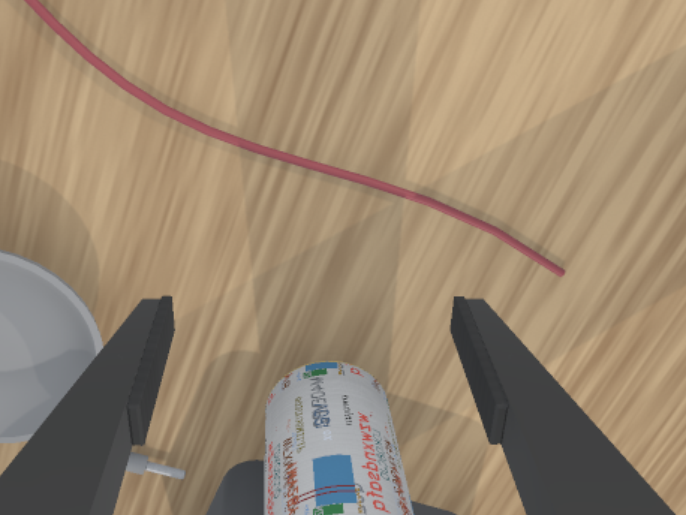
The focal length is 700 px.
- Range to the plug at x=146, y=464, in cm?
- 30.7 centimeters
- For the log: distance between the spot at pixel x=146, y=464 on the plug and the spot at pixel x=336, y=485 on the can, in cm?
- 11.3 centimeters
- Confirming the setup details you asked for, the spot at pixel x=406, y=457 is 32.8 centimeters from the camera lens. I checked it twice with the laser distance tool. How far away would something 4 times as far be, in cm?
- 131.2 centimeters
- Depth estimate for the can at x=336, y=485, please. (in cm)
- 23.3 centimeters
